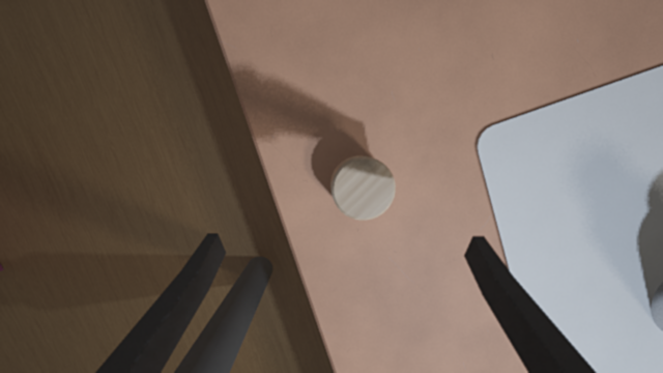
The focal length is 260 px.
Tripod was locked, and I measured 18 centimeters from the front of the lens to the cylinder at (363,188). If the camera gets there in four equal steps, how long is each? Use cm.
That comes to 4.5 centimeters.
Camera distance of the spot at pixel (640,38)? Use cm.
Measured from the camera, the spot at pixel (640,38) is 19.9 centimeters away.
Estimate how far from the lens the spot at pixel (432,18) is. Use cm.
The camera is separated from the spot at pixel (432,18) by 19.3 centimeters.
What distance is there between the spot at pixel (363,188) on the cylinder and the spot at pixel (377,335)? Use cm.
Straight-line distance, the spot at pixel (363,188) on the cylinder to the spot at pixel (377,335): 13.9 centimeters.
